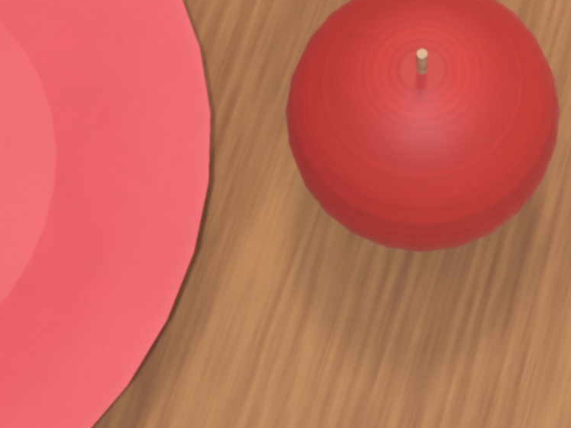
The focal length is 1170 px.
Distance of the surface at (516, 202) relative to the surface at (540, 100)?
2.7 centimeters.
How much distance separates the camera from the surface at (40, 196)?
35.3 centimeters.
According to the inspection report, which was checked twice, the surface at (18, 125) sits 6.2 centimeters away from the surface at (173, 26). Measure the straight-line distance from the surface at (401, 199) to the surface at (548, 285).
7.5 centimeters.
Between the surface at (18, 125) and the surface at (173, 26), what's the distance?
6.2 centimeters.
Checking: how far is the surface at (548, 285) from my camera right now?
35.9 centimeters.
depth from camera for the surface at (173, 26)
37.2 centimeters.
